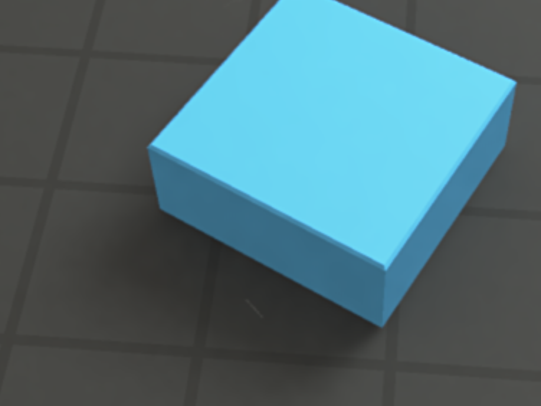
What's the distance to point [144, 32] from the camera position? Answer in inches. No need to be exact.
It's about 13 in away.
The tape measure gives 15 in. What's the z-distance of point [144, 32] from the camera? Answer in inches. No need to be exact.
No need to estimate: it's 15 in.
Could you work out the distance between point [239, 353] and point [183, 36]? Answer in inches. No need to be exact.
4 in
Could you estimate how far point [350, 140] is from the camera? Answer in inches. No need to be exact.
12 in.
